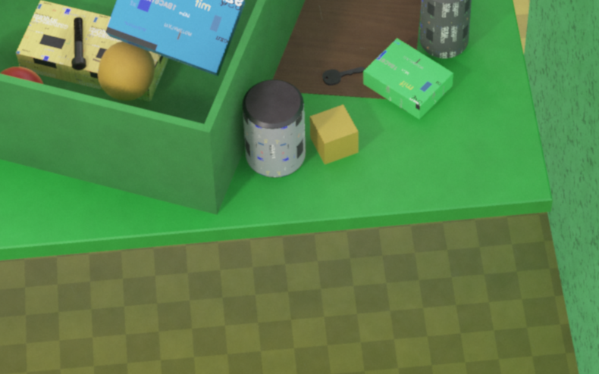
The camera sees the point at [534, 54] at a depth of 3.56m.
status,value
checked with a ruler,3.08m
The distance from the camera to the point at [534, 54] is 3.08m.
